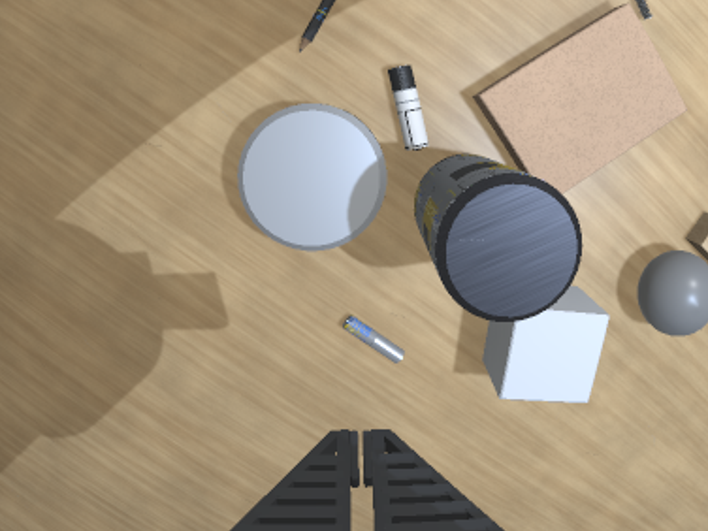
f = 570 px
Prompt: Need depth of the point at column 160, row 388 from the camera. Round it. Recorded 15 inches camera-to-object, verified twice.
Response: 15 inches

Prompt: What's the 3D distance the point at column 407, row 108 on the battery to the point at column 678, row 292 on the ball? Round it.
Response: 8 inches

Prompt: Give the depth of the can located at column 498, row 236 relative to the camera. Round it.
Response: 9 inches

